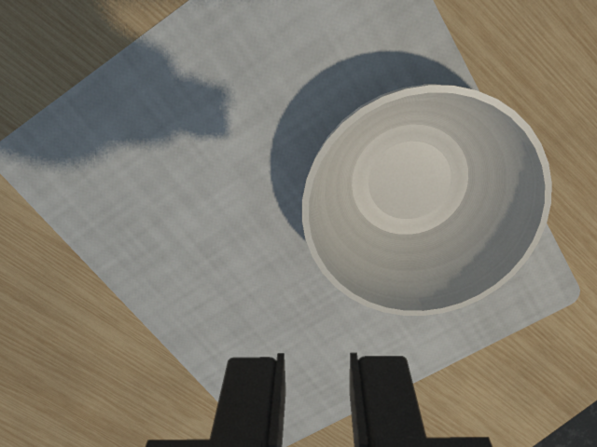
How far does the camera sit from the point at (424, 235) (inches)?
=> 11.4
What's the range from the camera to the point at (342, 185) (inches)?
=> 10.8
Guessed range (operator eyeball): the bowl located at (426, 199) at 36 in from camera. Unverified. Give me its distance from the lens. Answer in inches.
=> 11.2
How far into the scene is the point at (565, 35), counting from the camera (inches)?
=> 9.9
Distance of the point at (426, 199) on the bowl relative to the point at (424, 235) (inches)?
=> 0.8
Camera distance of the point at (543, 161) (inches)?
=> 9.1
